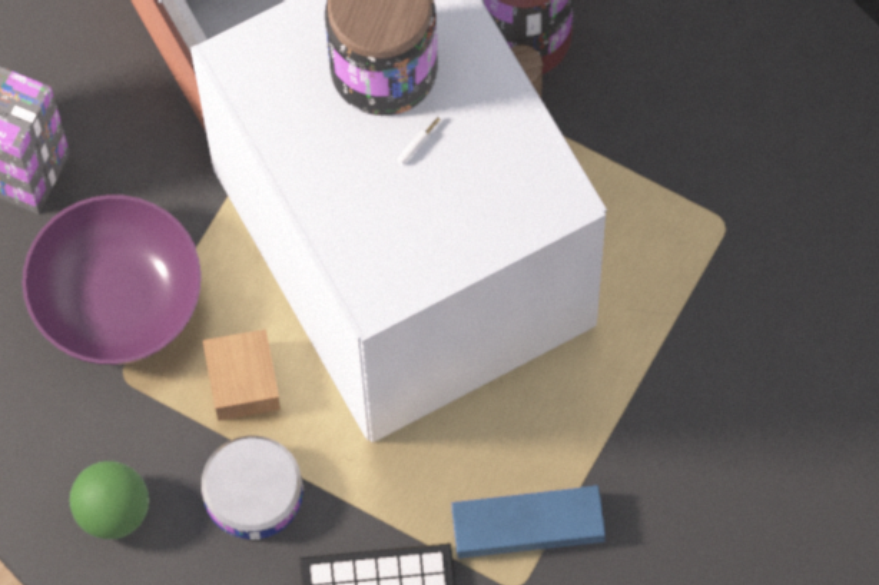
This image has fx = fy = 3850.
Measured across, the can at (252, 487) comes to 0.08 m.
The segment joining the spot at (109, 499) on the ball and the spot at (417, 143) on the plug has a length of 0.41 m.
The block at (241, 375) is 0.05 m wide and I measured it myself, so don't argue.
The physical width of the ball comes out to 0.06 m.
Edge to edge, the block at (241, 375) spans 0.05 m.
